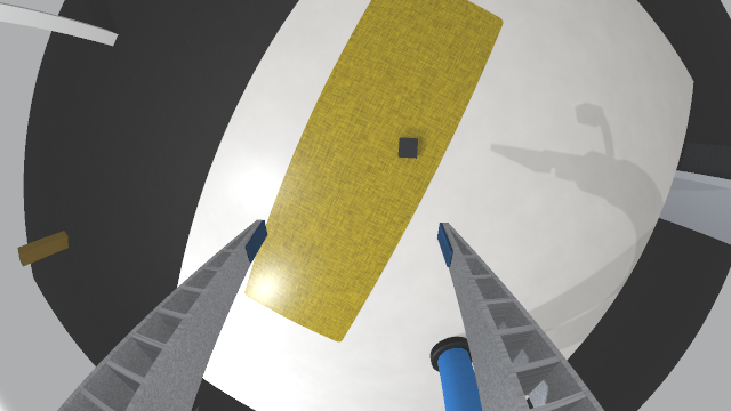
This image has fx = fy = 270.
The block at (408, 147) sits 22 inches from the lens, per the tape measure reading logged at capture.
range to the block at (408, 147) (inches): 22
